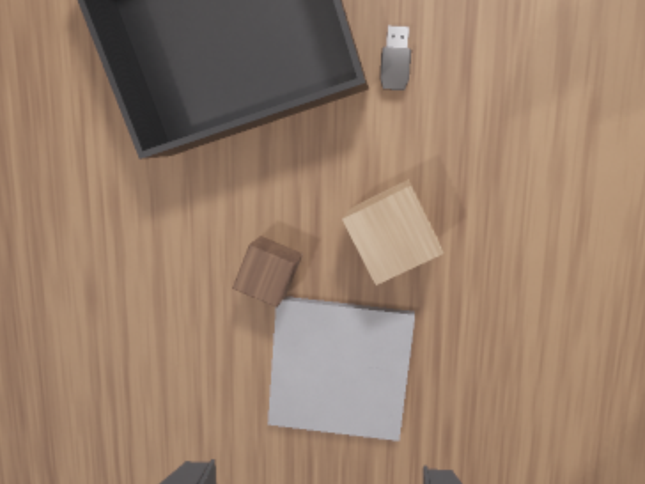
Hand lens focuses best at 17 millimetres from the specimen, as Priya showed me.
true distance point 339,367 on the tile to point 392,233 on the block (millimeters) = 108
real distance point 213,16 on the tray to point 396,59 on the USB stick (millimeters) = 111
